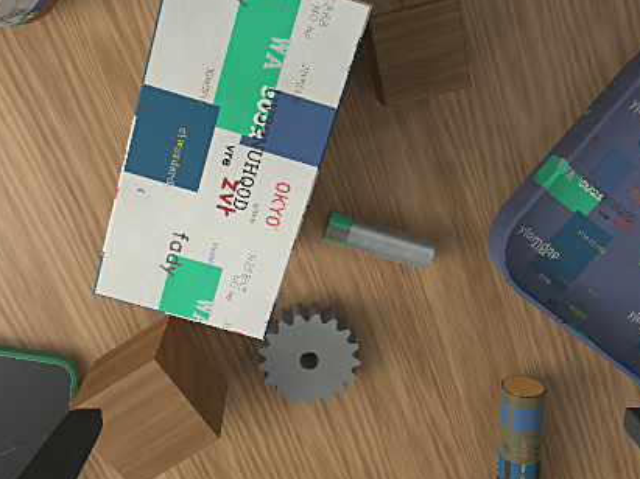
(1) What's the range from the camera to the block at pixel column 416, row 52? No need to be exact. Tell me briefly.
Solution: Roughly 26 centimeters from the viewpoint.
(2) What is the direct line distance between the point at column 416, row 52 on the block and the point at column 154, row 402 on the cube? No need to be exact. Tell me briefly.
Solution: Around 18 centimeters.
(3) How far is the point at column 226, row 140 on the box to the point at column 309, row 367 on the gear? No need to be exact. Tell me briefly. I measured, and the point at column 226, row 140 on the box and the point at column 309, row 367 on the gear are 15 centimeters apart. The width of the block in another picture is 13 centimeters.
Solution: It's 15 centimeters.
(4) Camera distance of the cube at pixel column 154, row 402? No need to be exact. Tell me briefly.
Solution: The camera is 29 centimeters from the cube at pixel column 154, row 402.
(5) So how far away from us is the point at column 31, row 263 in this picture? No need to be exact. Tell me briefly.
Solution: 32 centimeters.
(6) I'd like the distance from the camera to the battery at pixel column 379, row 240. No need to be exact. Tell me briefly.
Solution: Depth: 31 centimeters.
